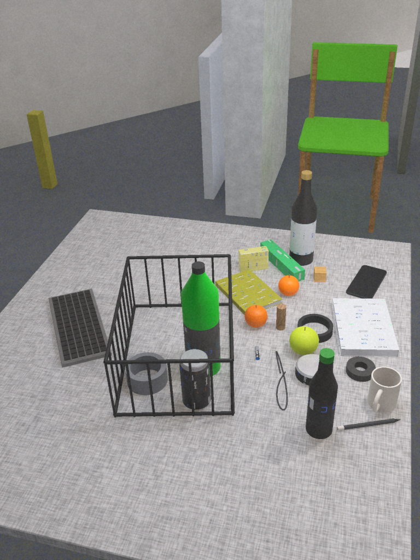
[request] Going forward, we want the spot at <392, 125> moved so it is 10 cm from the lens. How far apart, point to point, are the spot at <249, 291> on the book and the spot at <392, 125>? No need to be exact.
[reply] 309 cm.
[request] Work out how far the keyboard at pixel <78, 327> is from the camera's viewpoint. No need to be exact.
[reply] 166 cm.
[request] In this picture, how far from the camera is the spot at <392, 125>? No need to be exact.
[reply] 437 cm.
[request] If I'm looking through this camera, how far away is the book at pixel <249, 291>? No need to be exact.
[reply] 177 cm.
